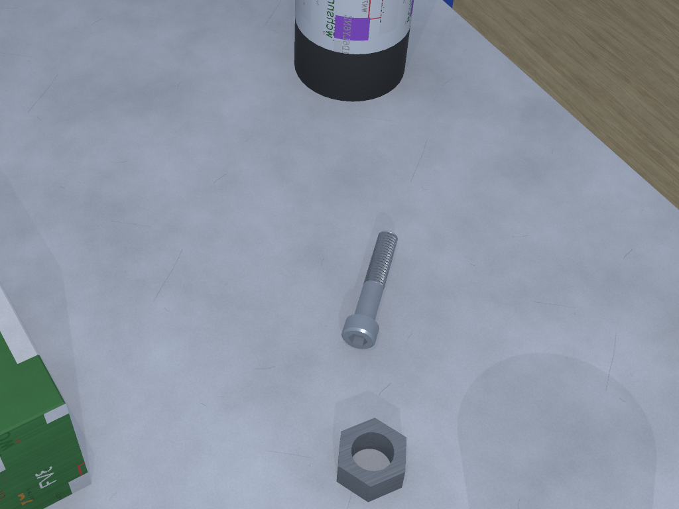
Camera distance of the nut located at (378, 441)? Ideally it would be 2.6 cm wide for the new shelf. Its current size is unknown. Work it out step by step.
Actual size ~ 3.2 cm
Endpoints: (339, 457), (405, 462)
Apparent size = sqrt((405 - 339)**2 + (462 - 457)**2) = 66 px
Focal length ~ 990 px
Distance = focal length * actual size / apparent size = 990 * 3.2 / 66 = 48.0 cm
